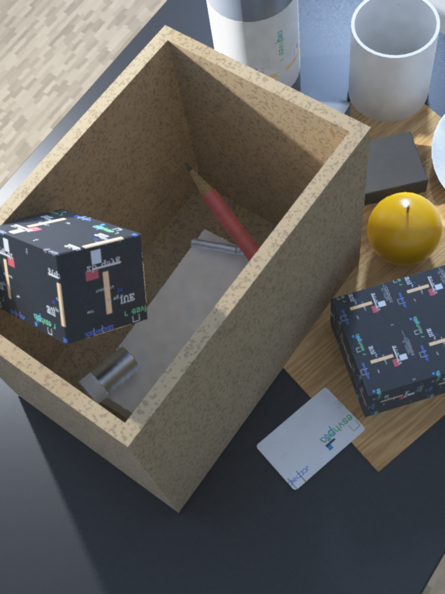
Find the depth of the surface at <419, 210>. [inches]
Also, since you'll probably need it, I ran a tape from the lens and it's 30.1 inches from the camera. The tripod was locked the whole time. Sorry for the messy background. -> 30.1 inches
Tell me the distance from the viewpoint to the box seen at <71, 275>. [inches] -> 21.8 inches
